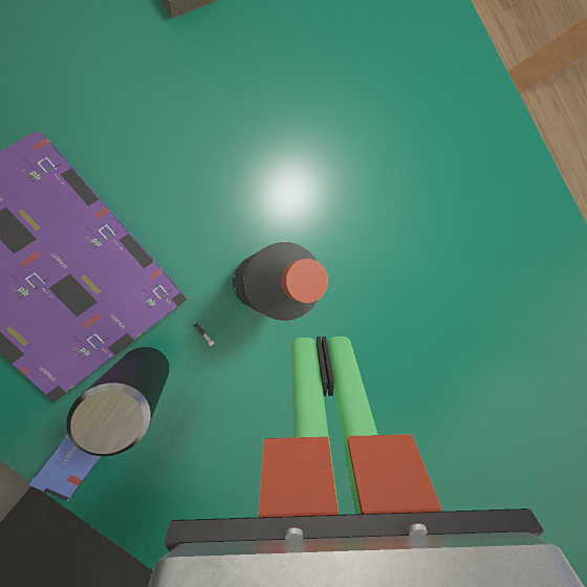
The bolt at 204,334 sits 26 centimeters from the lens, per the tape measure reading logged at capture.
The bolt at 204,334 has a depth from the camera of 26 centimeters.
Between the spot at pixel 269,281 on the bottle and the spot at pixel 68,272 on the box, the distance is 16.3 centimeters.
